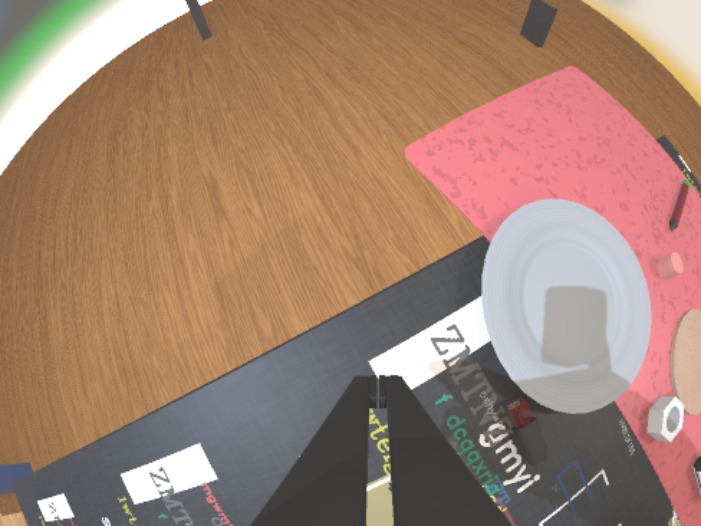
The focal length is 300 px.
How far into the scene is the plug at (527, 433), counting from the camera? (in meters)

It's 0.132 meters away.

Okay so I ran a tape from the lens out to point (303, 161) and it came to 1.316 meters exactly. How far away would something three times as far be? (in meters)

That comes to 3.948 meters.

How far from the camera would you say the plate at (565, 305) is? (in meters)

Depth: 0.163 meters.

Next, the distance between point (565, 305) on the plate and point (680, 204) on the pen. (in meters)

0.216 meters

